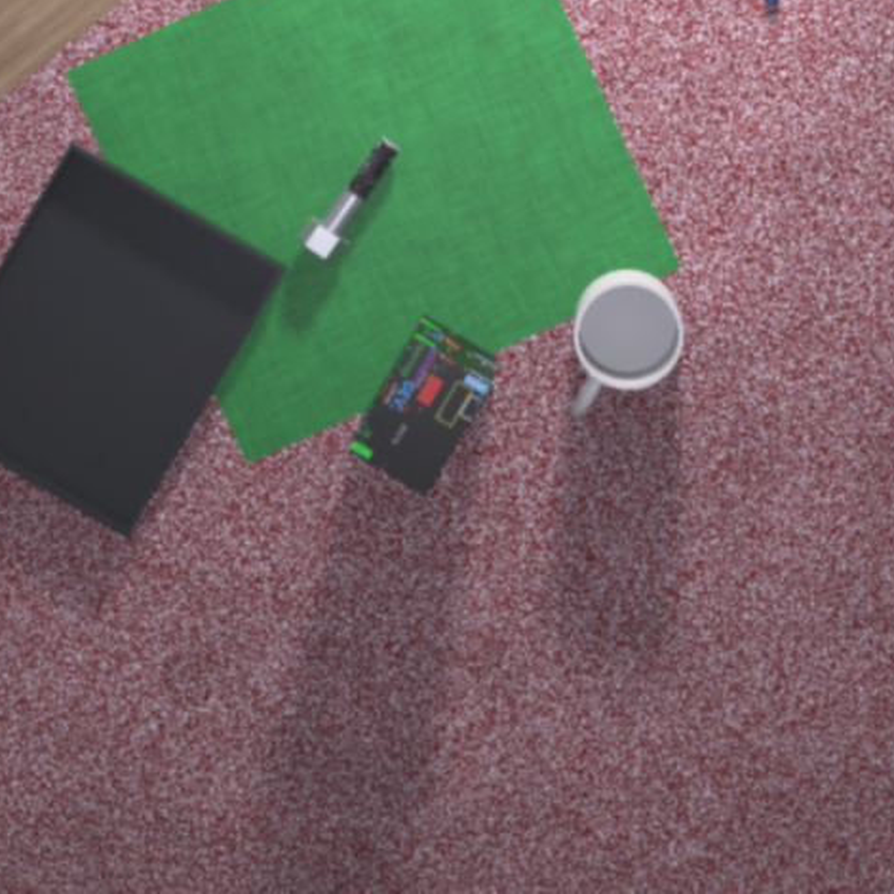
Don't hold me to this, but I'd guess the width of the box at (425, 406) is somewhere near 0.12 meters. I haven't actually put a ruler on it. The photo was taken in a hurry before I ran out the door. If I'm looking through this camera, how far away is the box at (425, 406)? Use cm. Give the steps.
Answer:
Physical size: about 6.6 cm
Endpoints: (385, 381), (465, 429)
Size in the image = sqrt((465 - 385)^2 + (429 - 381)^2) = 93 px
Focal length: about 3670 px
Depth = focal length * physical size / size in the image = 3670 * 6.6 / 93 = 260.5 cm
